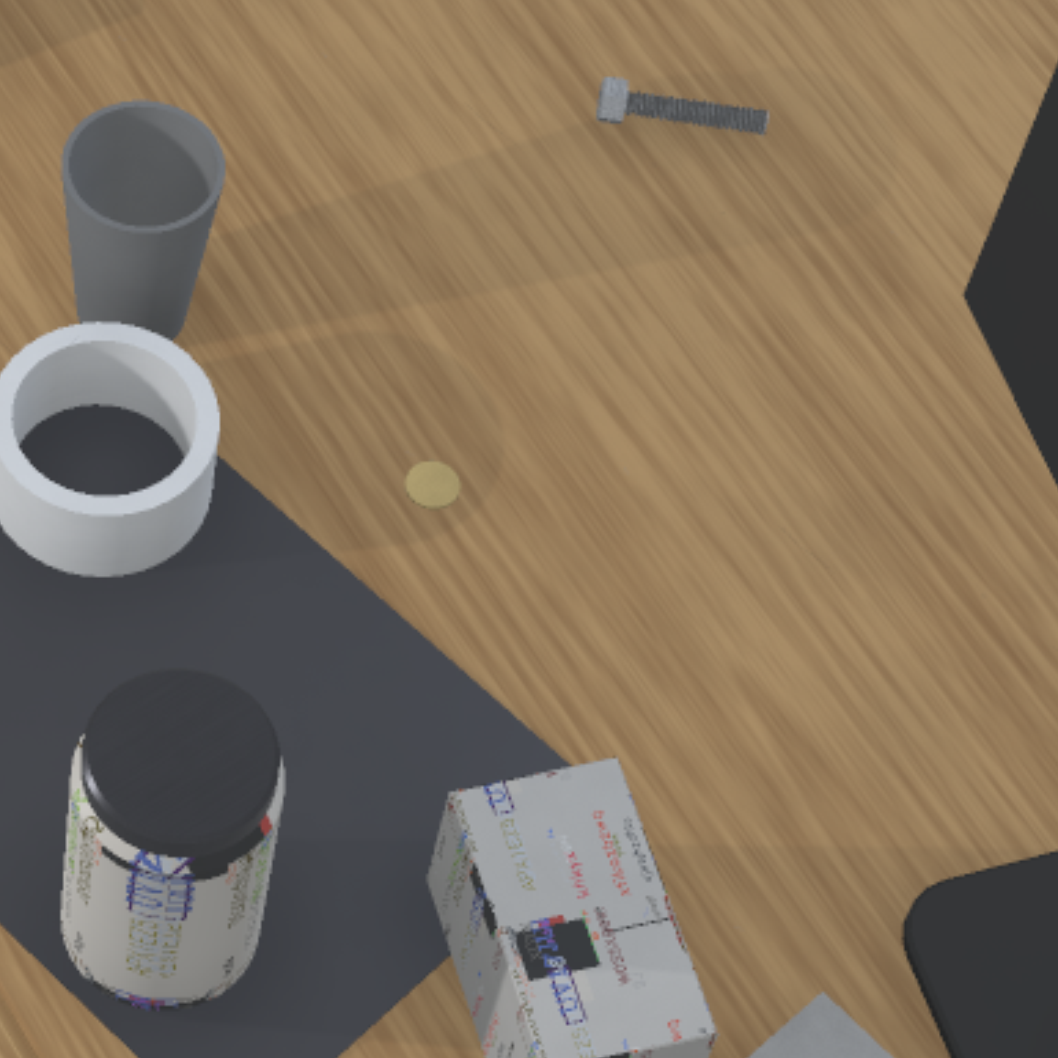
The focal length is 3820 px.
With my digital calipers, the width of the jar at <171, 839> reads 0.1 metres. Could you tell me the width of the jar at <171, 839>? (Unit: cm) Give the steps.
Real span ≈ 10.0 cm (given)
Answer: 10.0 cm
